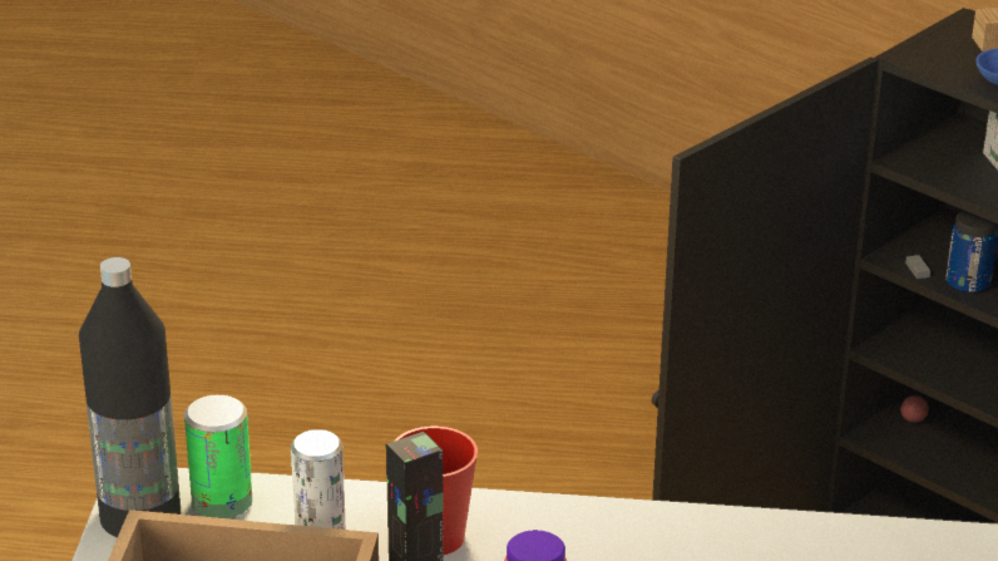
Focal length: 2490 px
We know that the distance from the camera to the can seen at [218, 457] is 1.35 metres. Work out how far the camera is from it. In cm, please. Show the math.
Distance from the camera ≈ 135.0 cm, as given
No estimate is needed, so the answer is 135.0 cm.
